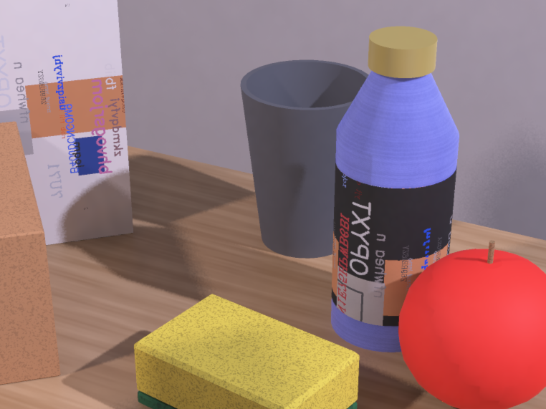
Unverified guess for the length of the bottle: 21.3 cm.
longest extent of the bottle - 15.4 cm
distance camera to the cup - 62.8 cm
